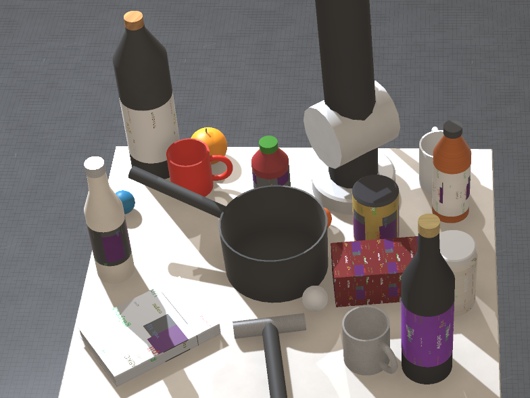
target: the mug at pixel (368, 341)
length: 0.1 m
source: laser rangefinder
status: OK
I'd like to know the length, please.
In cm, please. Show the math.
Real size = 10.0 cm (given)
So the length is 10.0 cm.
